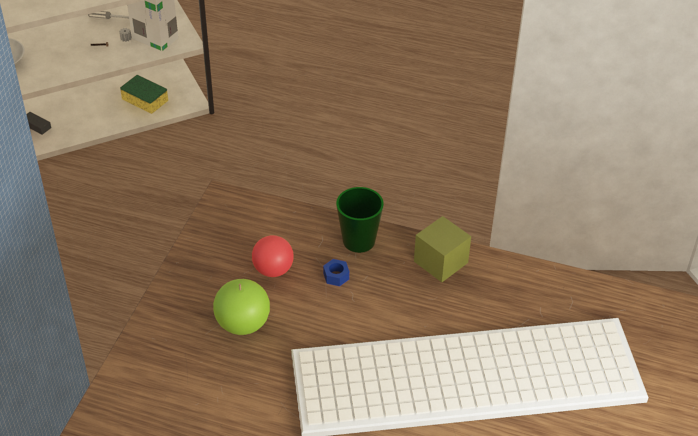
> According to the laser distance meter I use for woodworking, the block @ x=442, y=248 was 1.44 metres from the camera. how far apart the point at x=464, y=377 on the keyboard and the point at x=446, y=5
1.81 metres
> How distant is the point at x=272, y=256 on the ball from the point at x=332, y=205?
1.07 metres
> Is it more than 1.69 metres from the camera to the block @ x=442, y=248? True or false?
false
